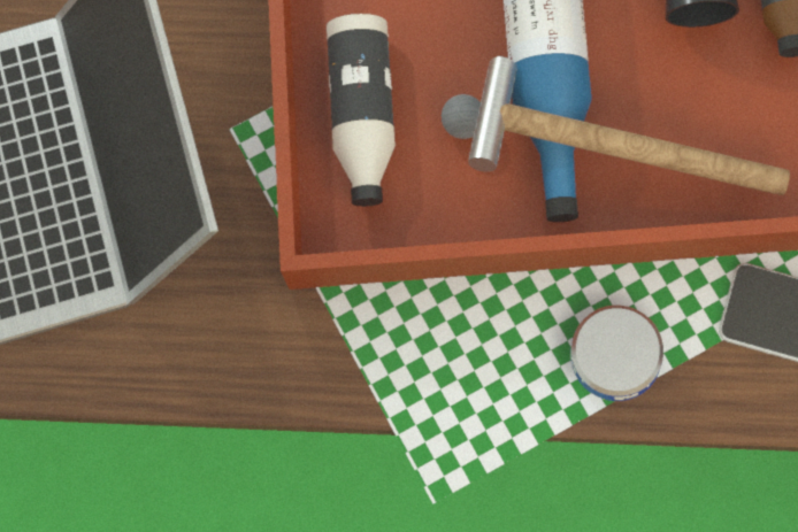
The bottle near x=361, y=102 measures 0.06 metres across.
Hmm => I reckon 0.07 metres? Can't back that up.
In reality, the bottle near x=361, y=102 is 0.06 metres wide.
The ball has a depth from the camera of 1.94 metres.
